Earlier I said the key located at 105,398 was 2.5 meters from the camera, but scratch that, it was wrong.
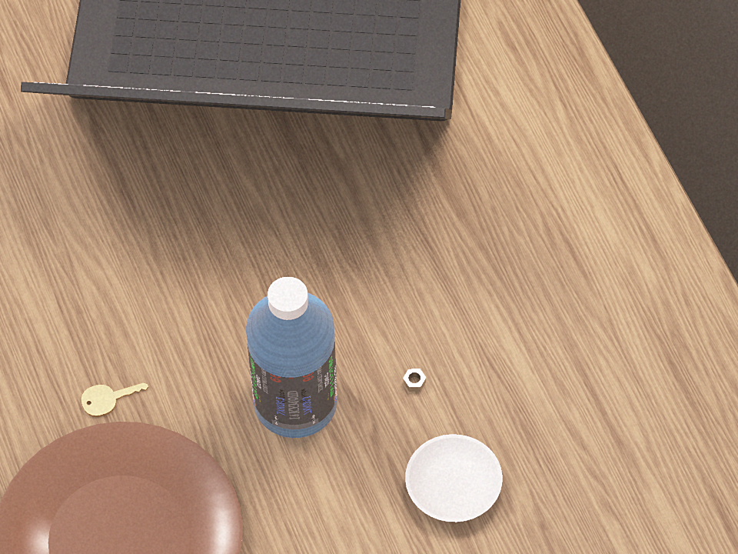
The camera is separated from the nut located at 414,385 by 2.1 meters.
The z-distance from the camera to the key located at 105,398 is 2.1 meters.
